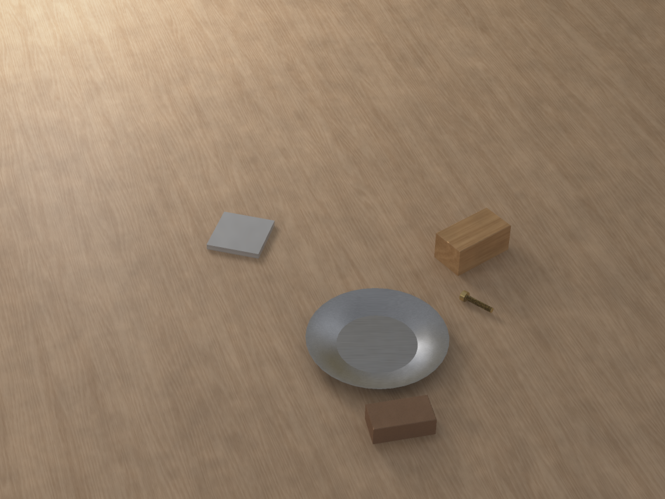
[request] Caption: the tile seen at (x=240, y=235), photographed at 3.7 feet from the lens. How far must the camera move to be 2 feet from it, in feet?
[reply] 1.7 feet
